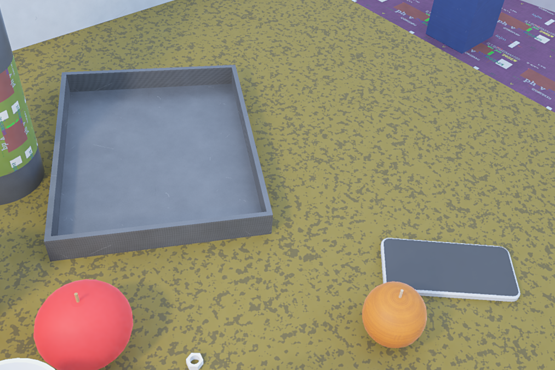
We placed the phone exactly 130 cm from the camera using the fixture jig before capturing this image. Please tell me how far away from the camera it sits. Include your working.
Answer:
Distance = 130.0 cm (from the question)
So the depth is 130.0 cm.
